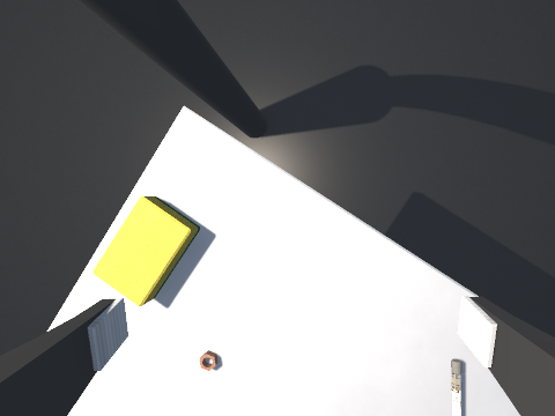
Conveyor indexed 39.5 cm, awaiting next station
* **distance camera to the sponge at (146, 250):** 34.8 cm.
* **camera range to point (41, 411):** 7.5 cm.
